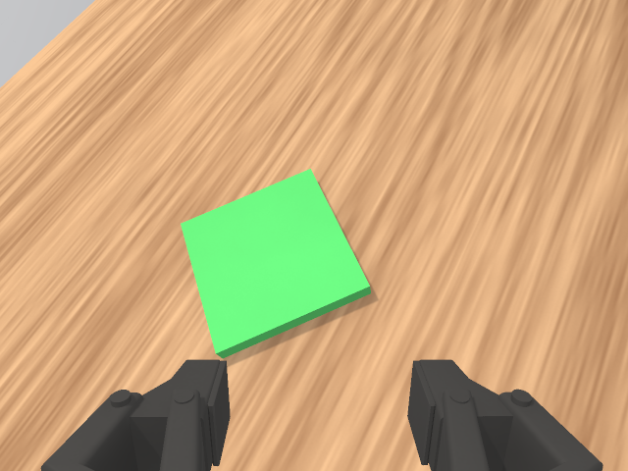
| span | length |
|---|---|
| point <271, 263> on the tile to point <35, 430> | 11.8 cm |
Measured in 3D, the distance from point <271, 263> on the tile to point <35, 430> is 11.8 cm.
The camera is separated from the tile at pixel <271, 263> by 19.2 cm.
